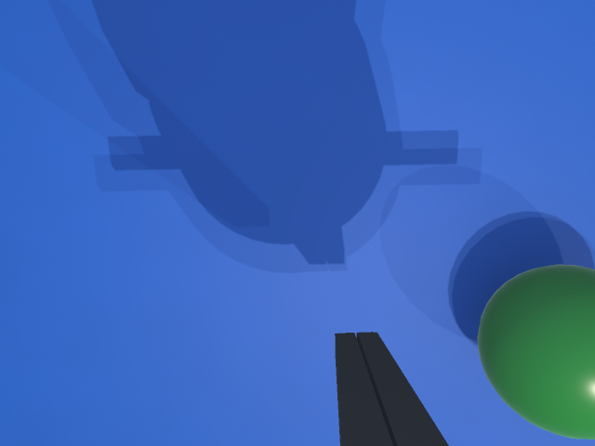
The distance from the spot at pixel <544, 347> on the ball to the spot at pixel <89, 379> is 17.2 cm.
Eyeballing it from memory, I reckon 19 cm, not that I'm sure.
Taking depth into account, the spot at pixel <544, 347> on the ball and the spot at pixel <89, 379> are 17.2 cm apart.
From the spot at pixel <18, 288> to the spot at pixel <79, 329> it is 2.8 cm.
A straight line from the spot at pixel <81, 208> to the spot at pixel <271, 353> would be 9.4 cm long.
